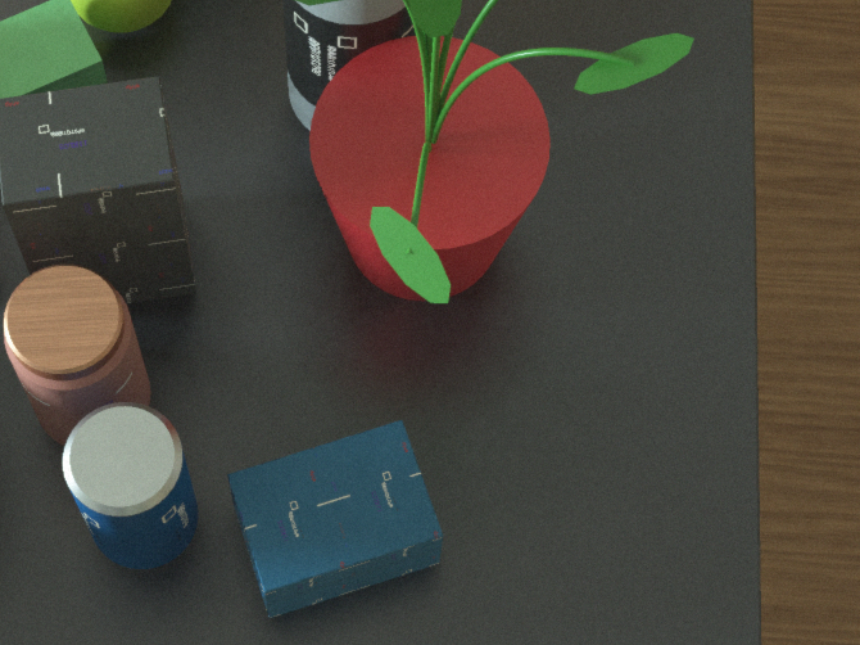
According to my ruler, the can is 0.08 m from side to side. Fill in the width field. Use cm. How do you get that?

Real size ≈ 8.0 cm, as given
So the width is 8.0 cm.
